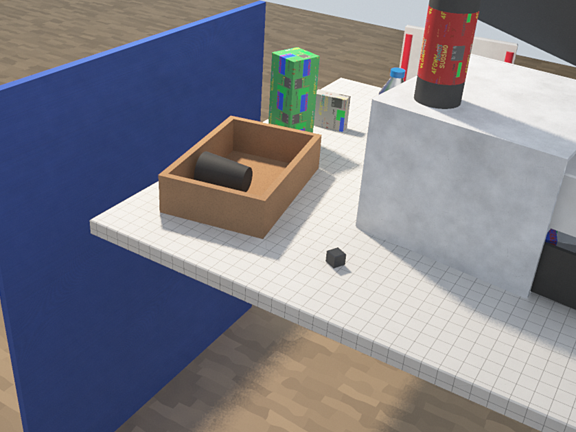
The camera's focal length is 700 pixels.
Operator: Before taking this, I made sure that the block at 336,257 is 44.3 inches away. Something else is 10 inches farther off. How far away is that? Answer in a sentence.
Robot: It works out to 54.3 inches.
